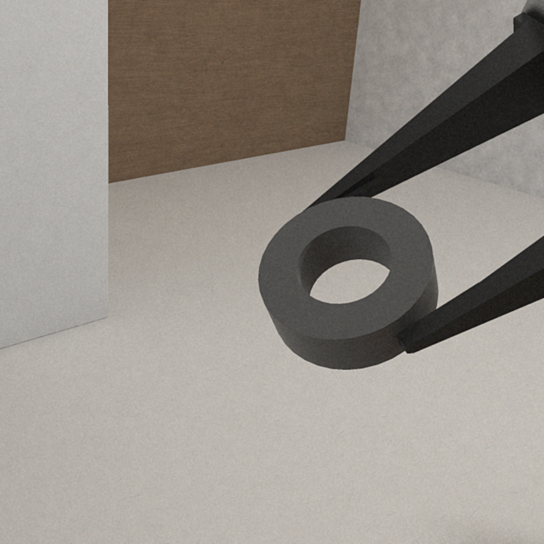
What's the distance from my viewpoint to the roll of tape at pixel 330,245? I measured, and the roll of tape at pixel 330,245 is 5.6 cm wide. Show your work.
Real size ≈ 5.6 cm (your figure)
Endpoints: (270, 315), (432, 250)
Apparent size = √((432 − 270)² + (315 − 250)²) = 175 px
Focal length ≈ 780 px
Depth = focal length × real size ÷ apparent size = 780 × 5.6 ÷ 175 = 25.0 cm
